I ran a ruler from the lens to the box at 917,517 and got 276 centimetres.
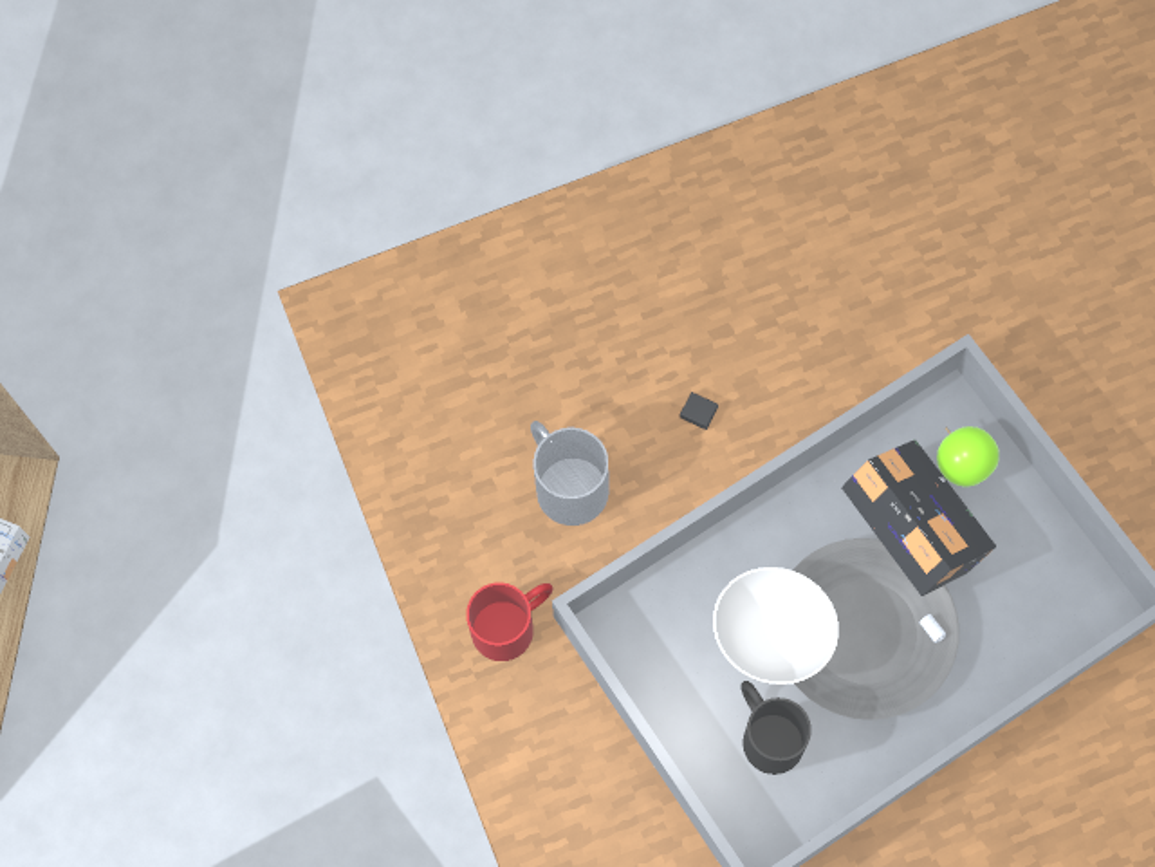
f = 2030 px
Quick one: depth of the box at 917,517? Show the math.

Distance = 276.0 cm, as given
There's nothing to calculate: the depth is 276.0 cm.
